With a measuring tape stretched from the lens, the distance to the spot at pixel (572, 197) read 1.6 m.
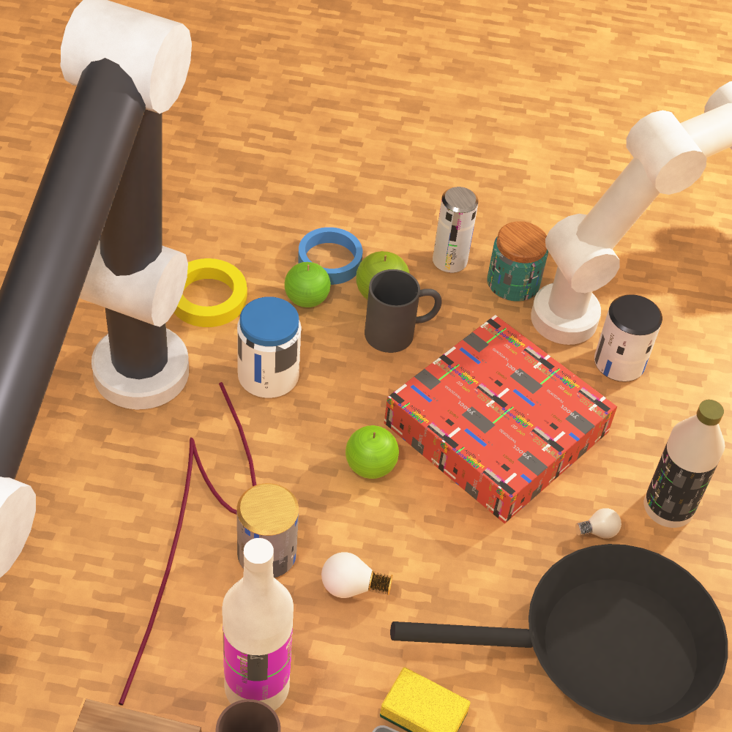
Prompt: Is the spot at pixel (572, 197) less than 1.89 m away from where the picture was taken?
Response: yep

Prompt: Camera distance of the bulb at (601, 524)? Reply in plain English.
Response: In camera coordinates, the bulb at (601, 524) has a depth of 1.28 m.

